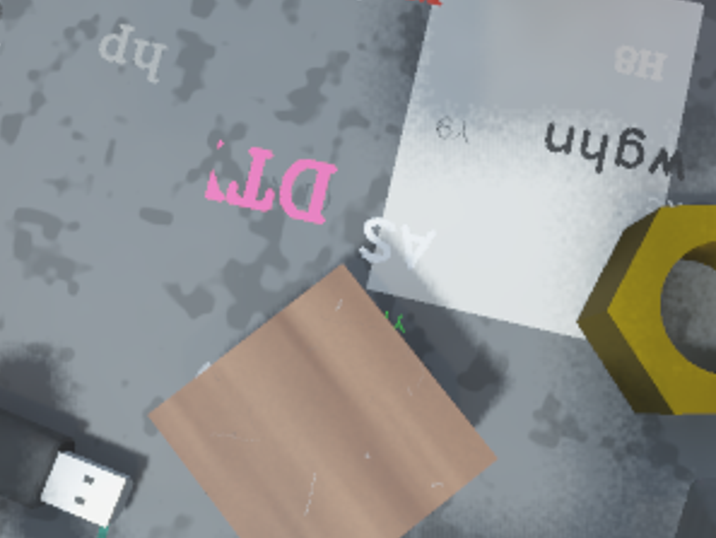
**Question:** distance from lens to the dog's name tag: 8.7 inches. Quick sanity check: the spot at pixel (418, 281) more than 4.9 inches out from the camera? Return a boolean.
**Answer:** true

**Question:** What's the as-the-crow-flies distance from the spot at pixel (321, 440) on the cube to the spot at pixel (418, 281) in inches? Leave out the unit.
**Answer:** 1.8

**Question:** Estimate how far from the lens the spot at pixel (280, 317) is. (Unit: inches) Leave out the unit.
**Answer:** 4.5

